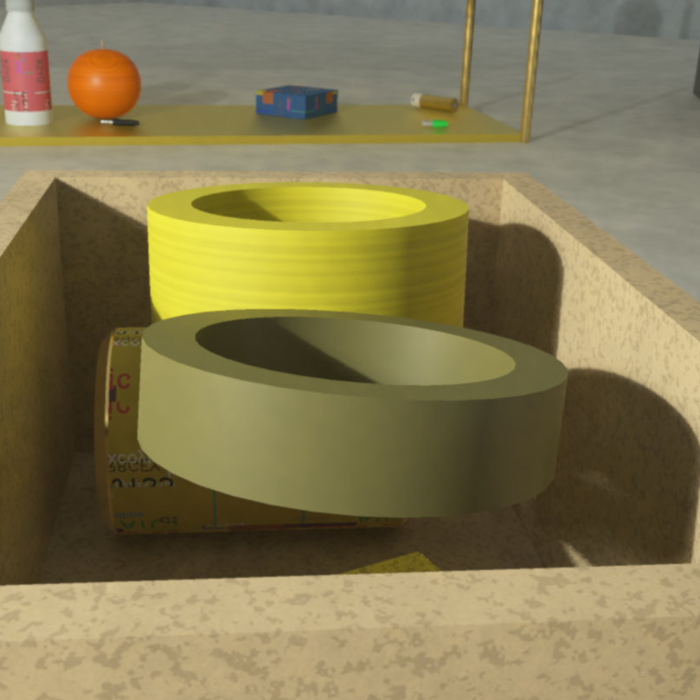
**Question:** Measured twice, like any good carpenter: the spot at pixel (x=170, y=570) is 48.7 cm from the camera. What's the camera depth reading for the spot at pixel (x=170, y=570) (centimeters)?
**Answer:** 48.7

